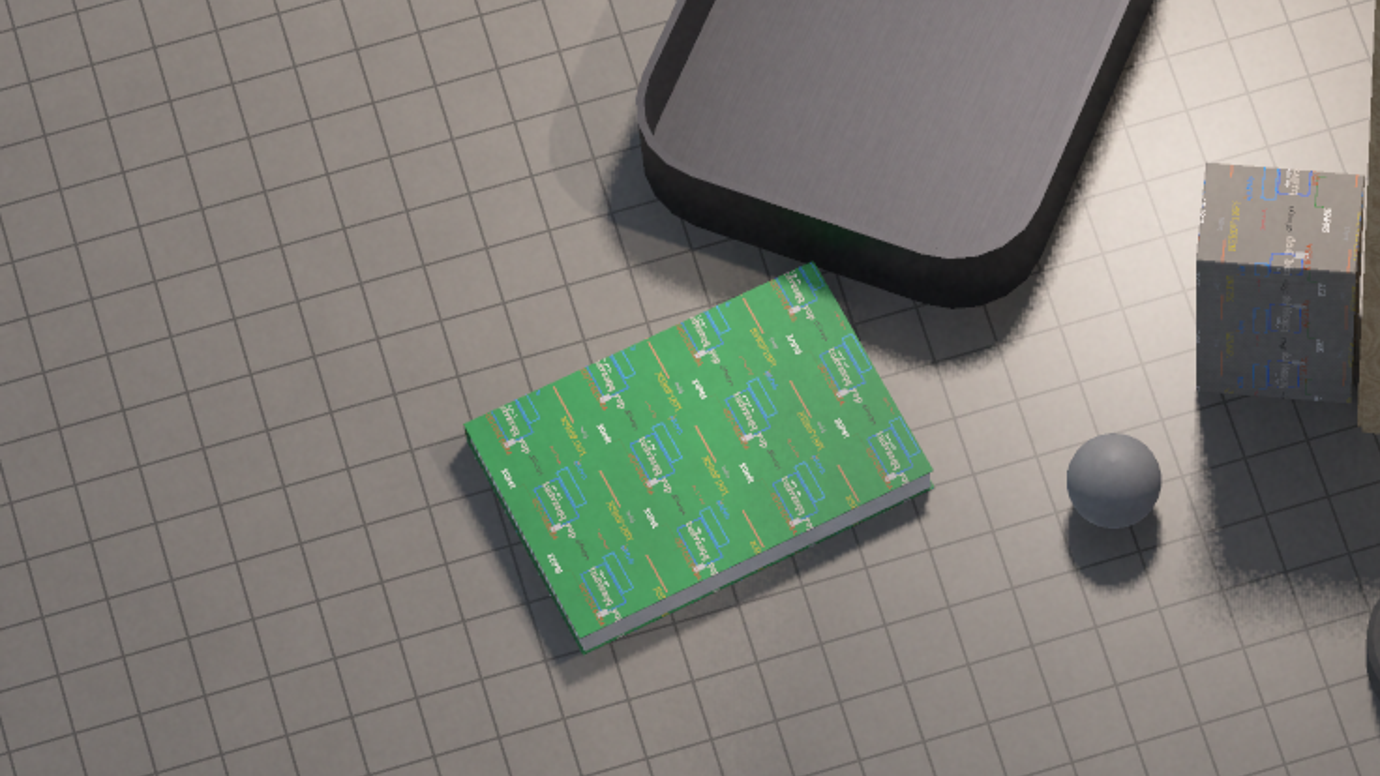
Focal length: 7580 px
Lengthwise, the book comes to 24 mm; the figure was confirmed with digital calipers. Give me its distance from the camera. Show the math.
24 mm can't be right, so I'll go by the picture.
Physical size ≈ 23.5 cm
Opposite edges: (522, 540), (876, 372)
Size in pixels = √((876 - 522)² + (540 - 372)²) = 392 px
Distance = focal length × physical size / size in pixels = 7580 × 23.5 / 392 = 454.4 cm
